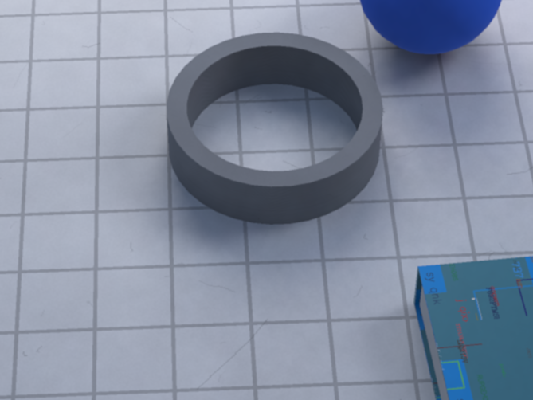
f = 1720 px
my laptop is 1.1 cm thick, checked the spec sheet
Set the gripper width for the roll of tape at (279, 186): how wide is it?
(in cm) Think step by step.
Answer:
Depth ~ 73.1 cm
Opposite edges: (167, 128), (381, 128)
Size in pixels = 381 - 167 = 214 px
Real size = depth * size in pixels / focal length = 73.1 * 214 / 1720 = 9.1 cm
